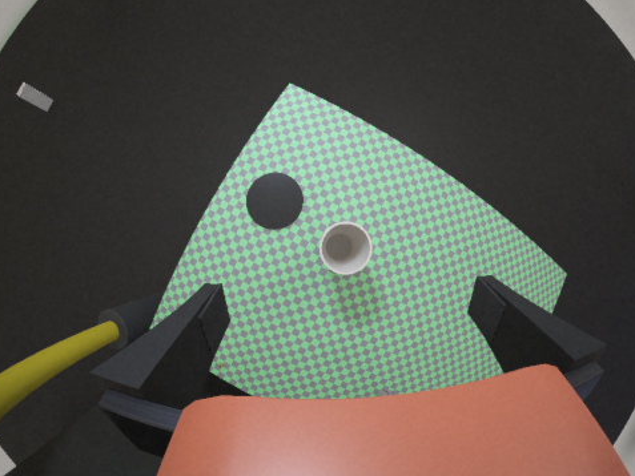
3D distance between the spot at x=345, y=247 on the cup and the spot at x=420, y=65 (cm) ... 118.2
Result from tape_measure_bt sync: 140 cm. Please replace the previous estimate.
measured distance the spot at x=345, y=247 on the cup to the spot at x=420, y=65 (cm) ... 140
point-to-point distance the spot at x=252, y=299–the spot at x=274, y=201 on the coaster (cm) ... 21.1
